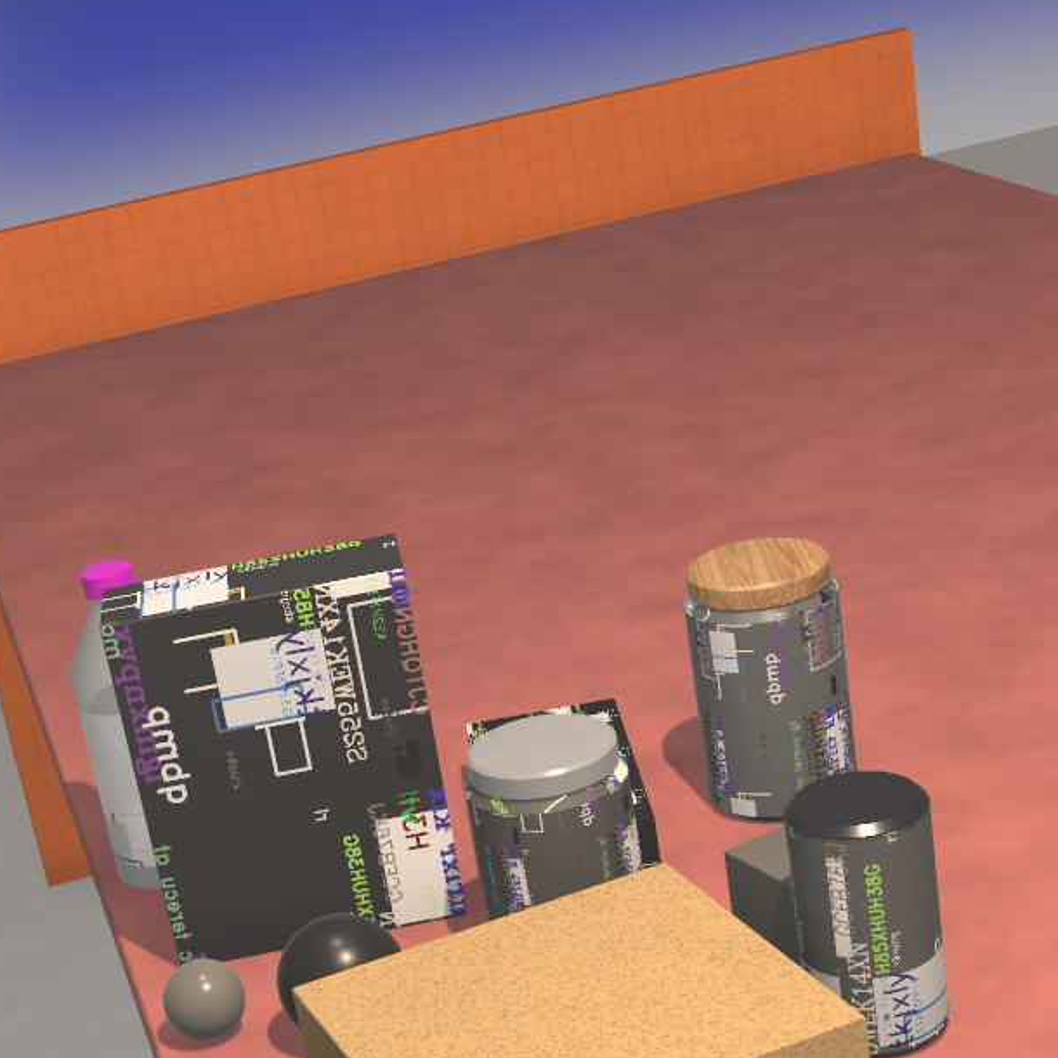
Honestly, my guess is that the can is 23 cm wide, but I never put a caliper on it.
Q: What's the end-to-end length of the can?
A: It comes to about 13 cm.
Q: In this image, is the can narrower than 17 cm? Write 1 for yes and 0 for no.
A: 1
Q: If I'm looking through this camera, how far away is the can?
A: The depth is 113 cm.
